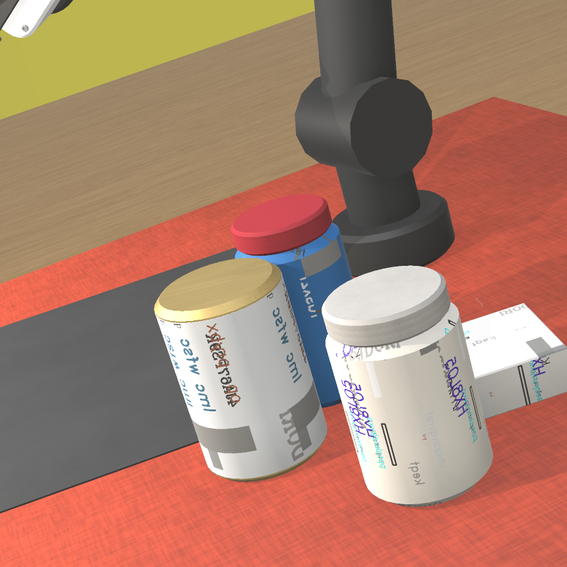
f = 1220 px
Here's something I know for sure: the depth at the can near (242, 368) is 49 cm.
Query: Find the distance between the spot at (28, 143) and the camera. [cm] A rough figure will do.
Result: The spot at (28, 143) sits 340 cm from the camera.
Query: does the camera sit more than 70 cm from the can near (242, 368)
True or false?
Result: false
